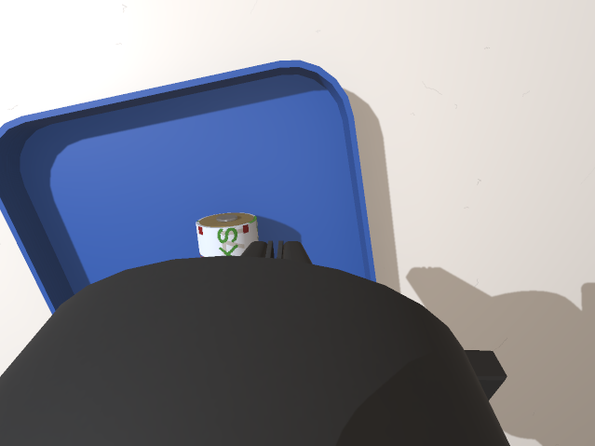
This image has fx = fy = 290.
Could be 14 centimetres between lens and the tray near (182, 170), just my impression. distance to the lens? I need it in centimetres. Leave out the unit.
16.9
